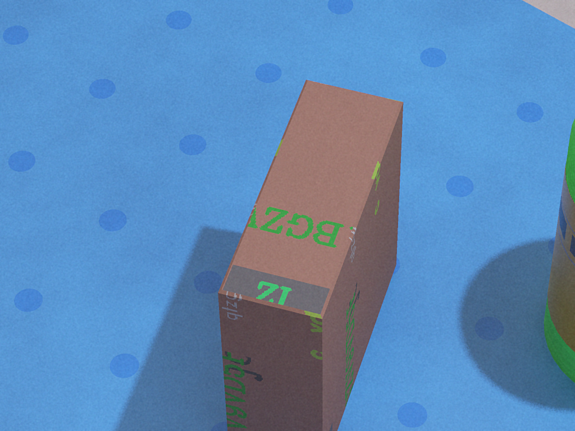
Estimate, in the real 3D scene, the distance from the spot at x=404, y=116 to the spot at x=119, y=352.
5.2 inches
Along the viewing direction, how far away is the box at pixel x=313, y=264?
23 inches
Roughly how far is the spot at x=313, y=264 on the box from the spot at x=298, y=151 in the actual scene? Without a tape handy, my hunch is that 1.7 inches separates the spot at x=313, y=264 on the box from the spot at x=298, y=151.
1.6 inches
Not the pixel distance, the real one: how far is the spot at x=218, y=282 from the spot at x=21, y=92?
4.2 inches
